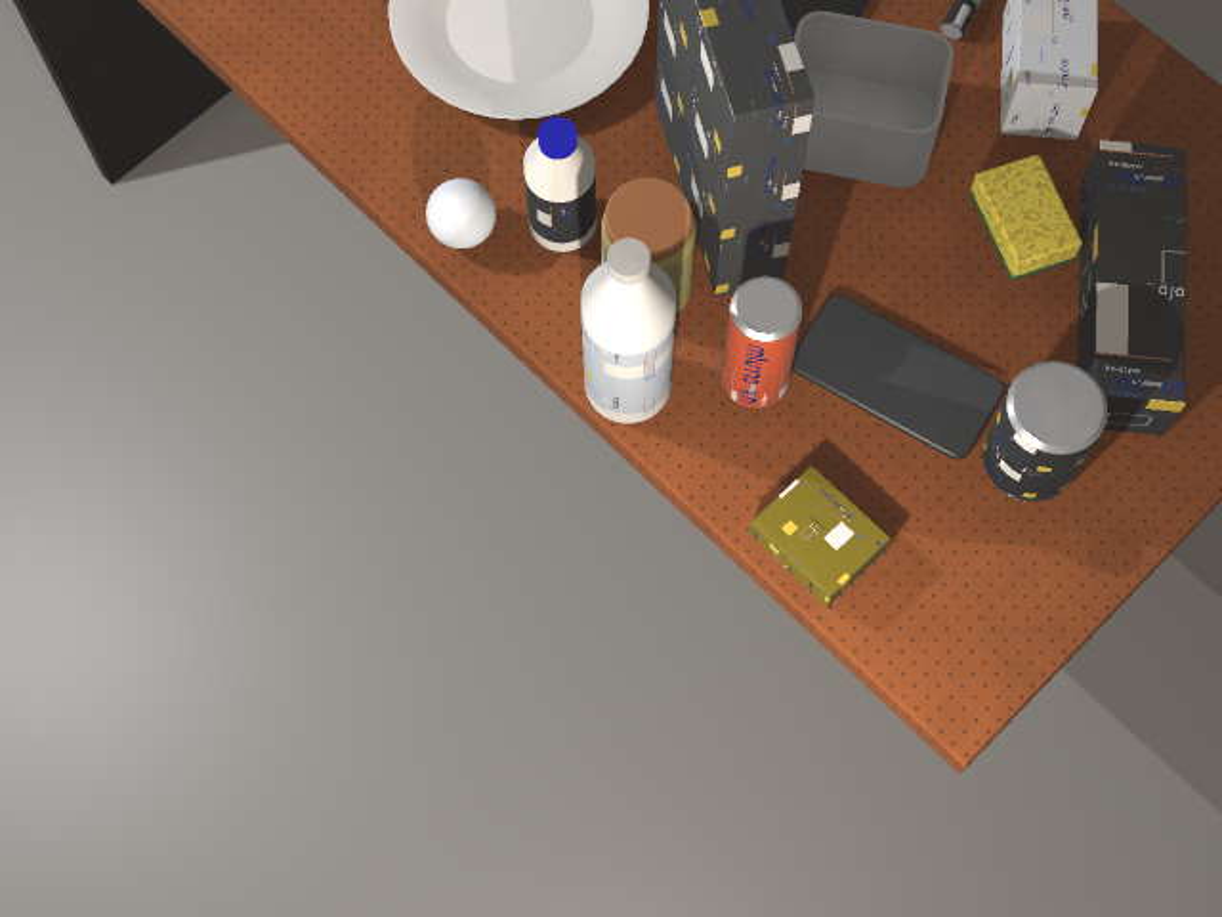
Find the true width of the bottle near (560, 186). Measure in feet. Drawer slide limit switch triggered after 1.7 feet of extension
about 0.2 feet
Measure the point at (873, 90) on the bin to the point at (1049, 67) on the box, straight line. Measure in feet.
about 0.5 feet
